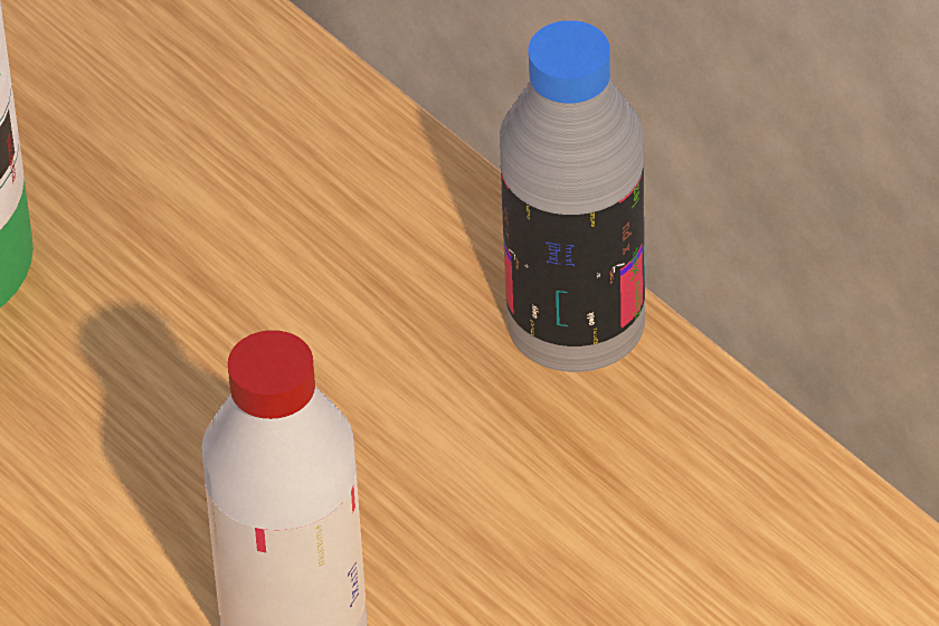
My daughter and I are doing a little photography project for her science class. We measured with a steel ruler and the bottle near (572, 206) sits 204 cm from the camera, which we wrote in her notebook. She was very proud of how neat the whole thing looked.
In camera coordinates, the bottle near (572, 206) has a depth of 204 cm.
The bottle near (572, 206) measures 5 cm across.
